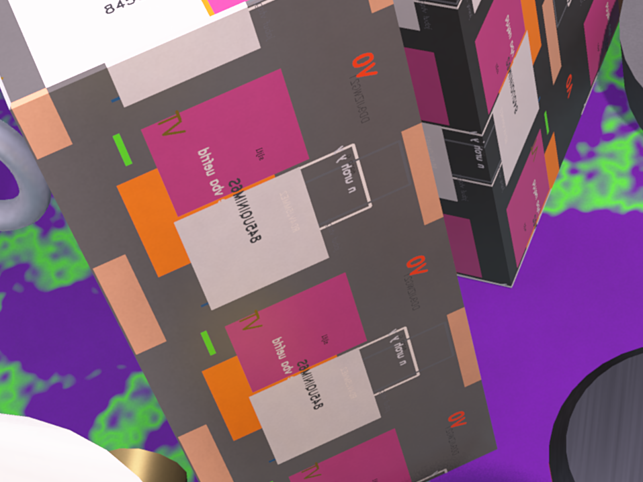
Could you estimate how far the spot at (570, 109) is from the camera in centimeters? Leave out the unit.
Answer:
59.6
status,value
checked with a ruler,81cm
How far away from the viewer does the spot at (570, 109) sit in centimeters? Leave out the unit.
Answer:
81
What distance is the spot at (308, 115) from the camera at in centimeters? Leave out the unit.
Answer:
55.5
